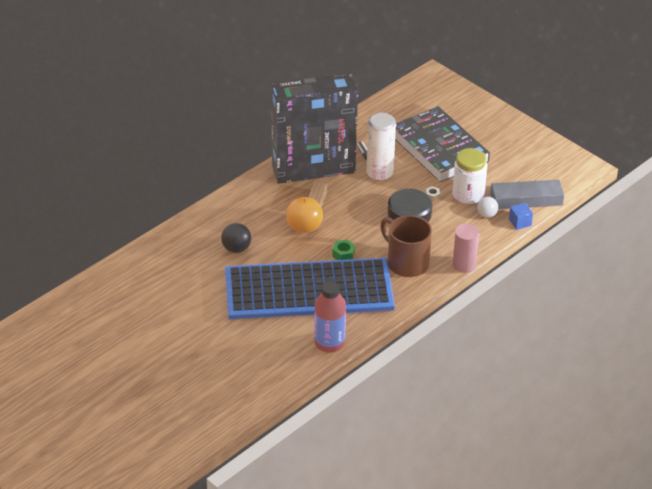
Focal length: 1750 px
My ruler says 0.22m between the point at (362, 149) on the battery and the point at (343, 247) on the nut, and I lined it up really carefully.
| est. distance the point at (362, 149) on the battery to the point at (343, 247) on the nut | 0.22m |
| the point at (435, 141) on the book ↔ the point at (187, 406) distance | 0.64m |
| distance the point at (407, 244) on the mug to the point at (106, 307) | 0.43m |
